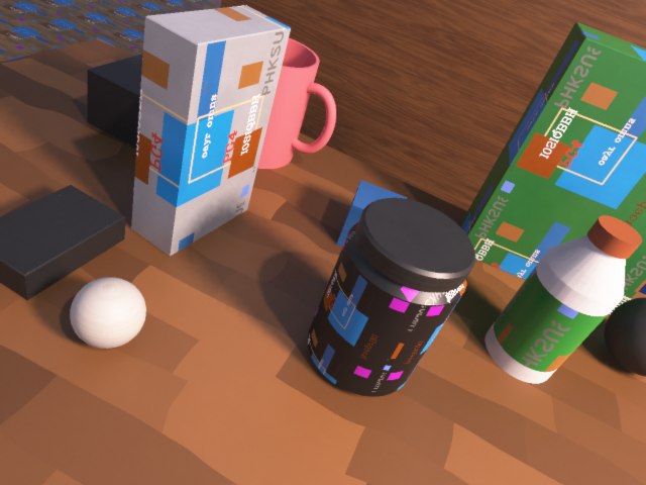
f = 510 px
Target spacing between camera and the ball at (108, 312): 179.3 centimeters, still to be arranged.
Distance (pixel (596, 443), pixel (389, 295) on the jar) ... 21.8 centimeters
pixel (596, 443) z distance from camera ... 36.9 centimeters
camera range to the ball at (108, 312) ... 29 centimeters
